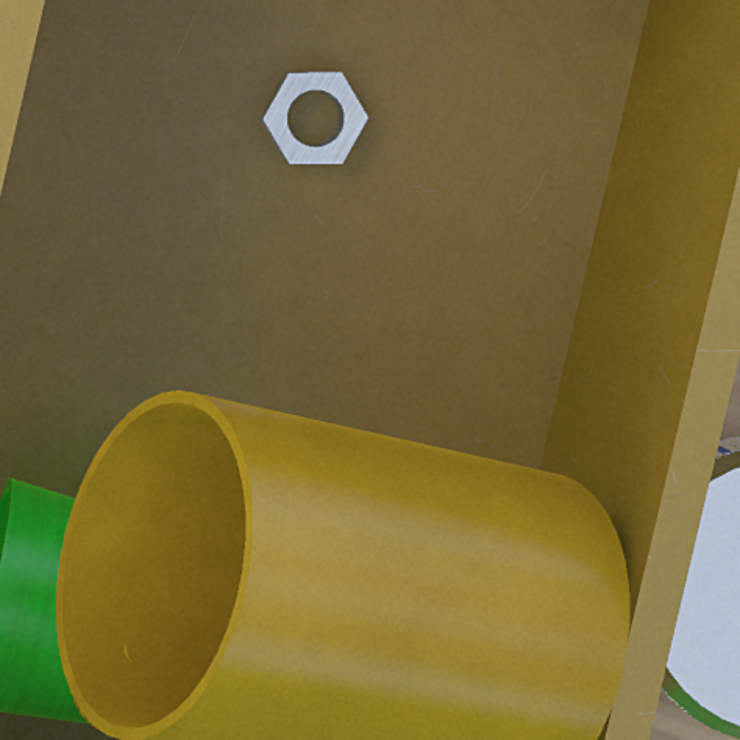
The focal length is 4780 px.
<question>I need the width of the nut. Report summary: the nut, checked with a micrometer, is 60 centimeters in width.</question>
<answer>60 centimeters can't be right. It looks like about 3.1 centimeters.</answer>
